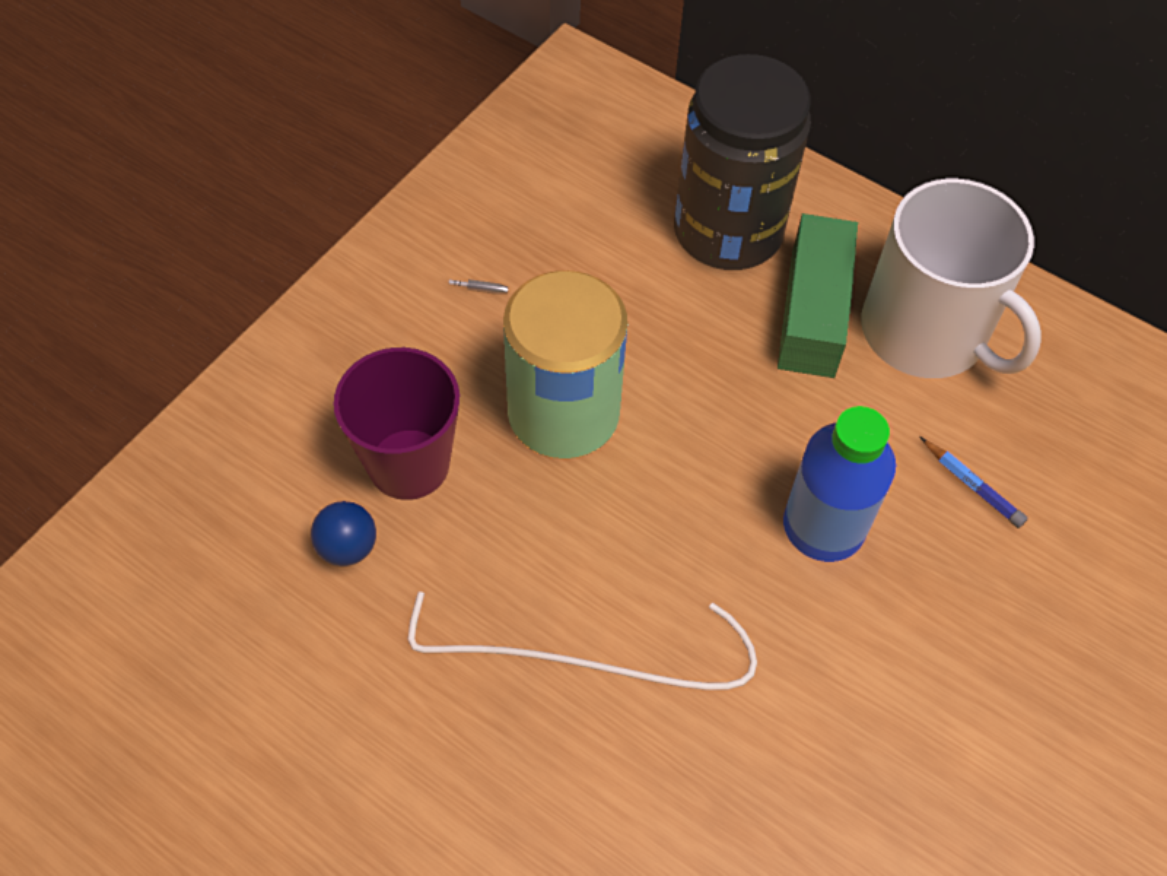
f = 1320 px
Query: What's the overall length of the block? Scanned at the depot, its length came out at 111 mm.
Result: 111 mm.
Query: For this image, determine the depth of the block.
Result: 871 mm.
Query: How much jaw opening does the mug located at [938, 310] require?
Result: 97 mm.
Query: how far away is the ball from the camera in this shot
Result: 779 mm.
